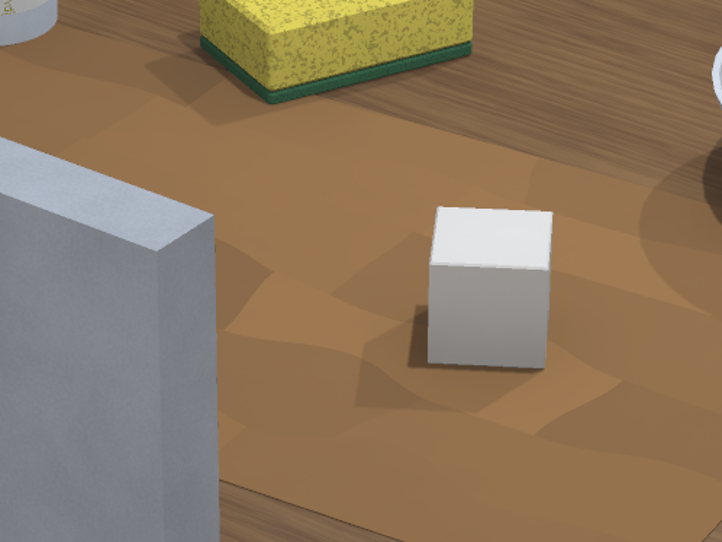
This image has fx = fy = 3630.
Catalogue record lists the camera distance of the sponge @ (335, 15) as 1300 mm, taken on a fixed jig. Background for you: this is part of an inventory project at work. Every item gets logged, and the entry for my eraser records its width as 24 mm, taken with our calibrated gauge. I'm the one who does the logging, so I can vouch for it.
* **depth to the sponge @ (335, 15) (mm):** 1300
